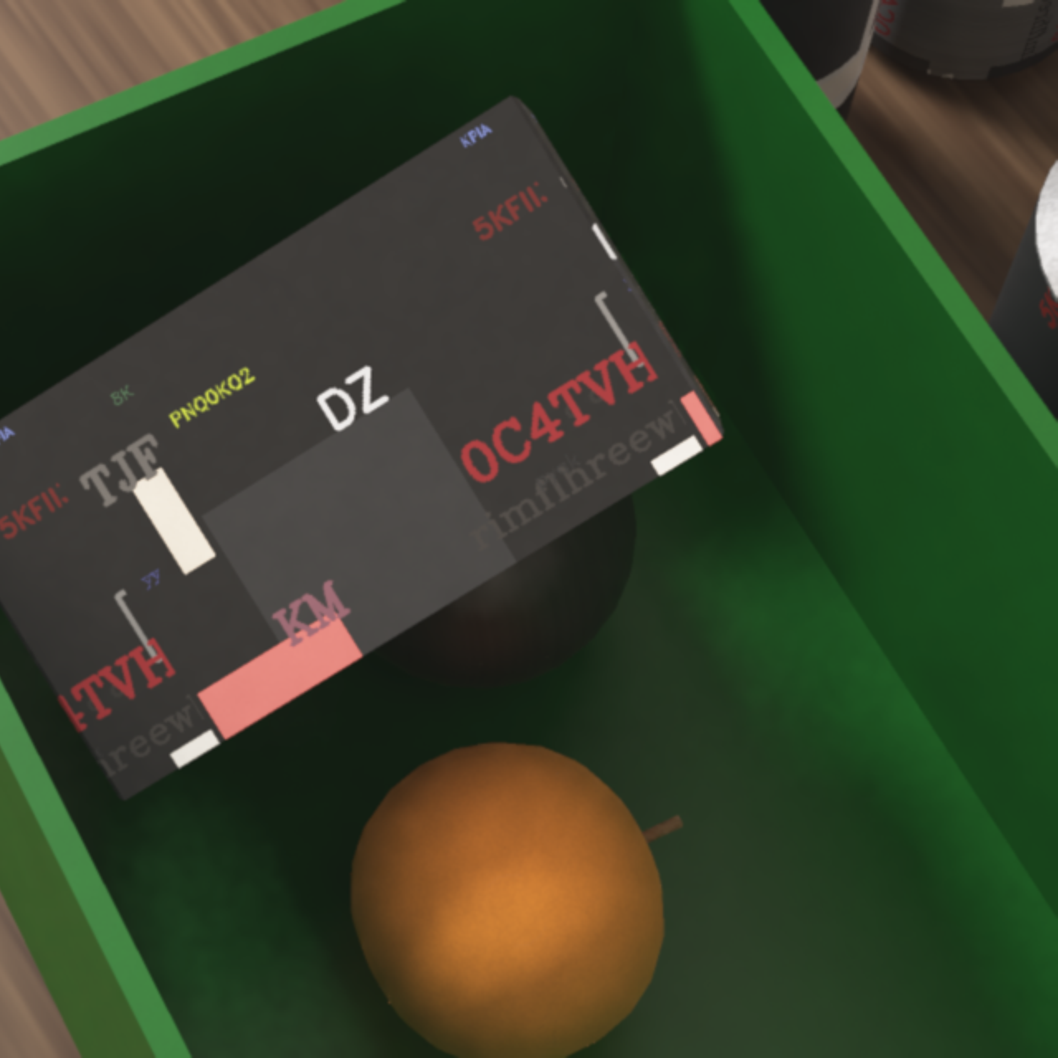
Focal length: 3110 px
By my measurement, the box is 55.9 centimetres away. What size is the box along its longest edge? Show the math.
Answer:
Depth ≈ 55.9 cm (from the question)
Opposite edges: (20, 636), (624, 261)
Apparent span = √((624 − 20)² + (636 − 261)²) = 711 px
True span = depth × apparent span ÷ focal length = 55.9 × 711 ÷ 3110 = 12.8 cm
